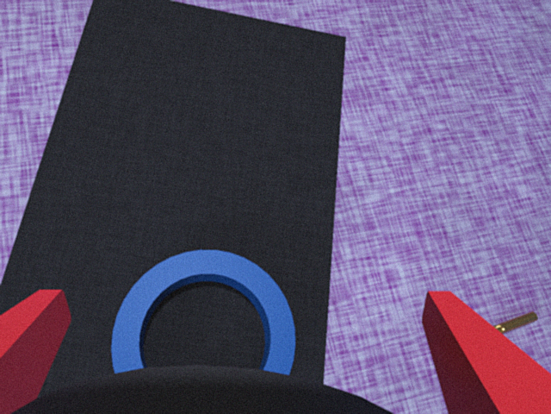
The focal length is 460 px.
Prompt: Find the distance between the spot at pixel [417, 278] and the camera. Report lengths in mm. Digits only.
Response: 329

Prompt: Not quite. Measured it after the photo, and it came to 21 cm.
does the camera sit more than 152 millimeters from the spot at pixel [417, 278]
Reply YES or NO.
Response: YES.

